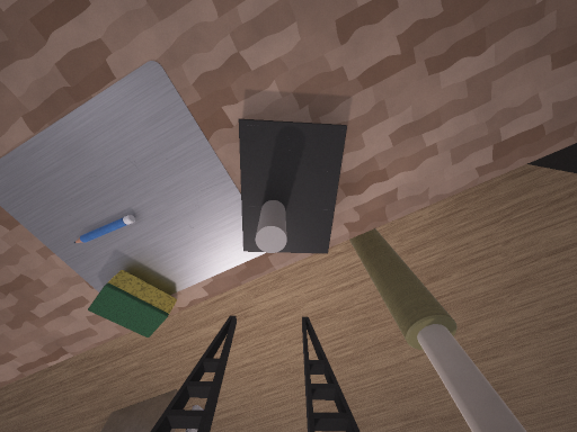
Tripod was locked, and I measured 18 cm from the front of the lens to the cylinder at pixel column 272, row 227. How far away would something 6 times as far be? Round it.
108 cm
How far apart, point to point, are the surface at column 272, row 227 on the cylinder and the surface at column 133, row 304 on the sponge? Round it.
23 cm
